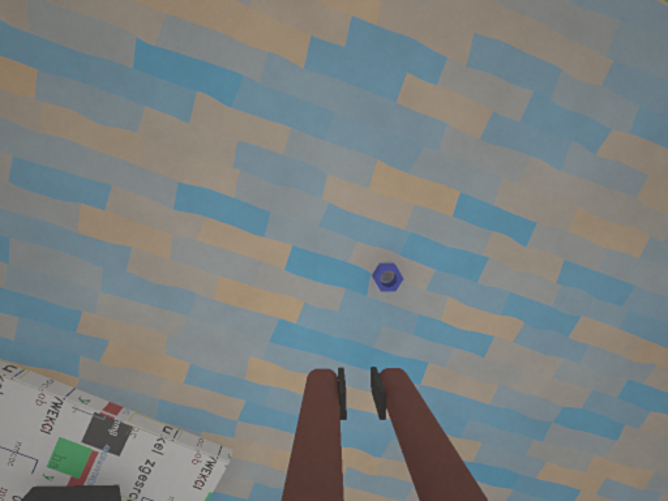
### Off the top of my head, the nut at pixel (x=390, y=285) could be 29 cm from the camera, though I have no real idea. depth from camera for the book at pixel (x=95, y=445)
26.2 cm

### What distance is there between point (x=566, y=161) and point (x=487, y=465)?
26.6 cm

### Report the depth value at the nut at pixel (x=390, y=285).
24.9 cm

